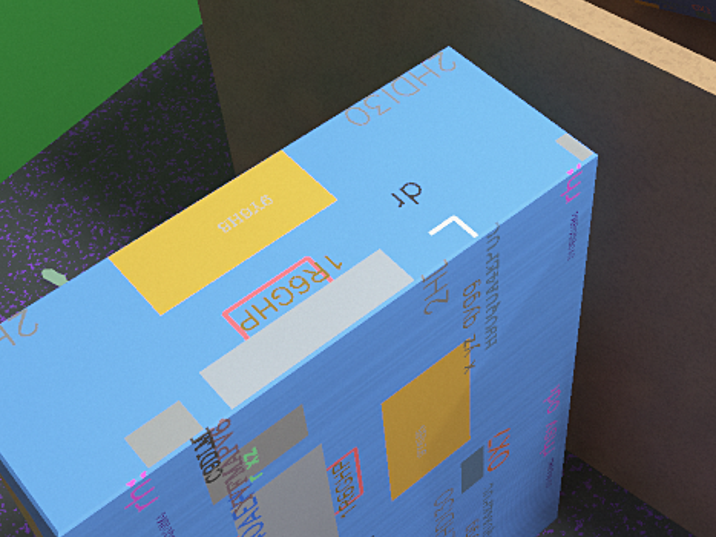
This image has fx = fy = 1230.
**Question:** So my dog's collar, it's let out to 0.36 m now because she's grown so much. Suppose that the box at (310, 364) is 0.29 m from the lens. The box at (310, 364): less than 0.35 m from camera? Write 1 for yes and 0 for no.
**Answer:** 1

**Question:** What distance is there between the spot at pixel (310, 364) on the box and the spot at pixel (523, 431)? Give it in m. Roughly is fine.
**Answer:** about 0.14 m

